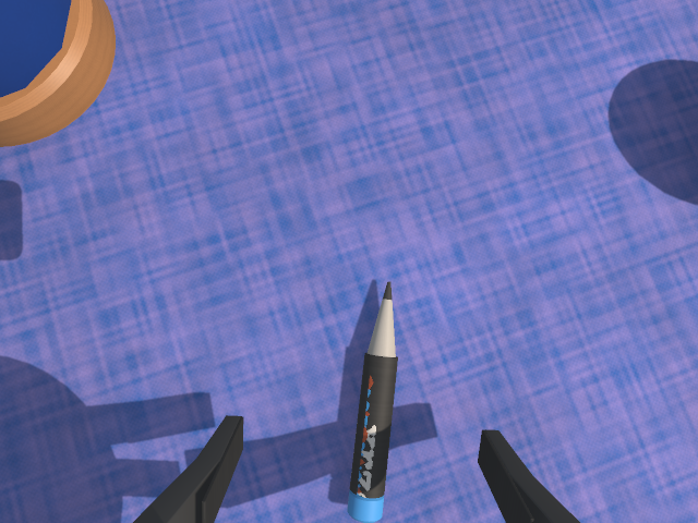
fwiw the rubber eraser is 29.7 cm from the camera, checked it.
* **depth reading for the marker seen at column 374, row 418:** 14.4 cm.
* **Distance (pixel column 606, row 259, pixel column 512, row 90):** 8.4 cm.
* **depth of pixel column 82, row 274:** 15.9 cm.
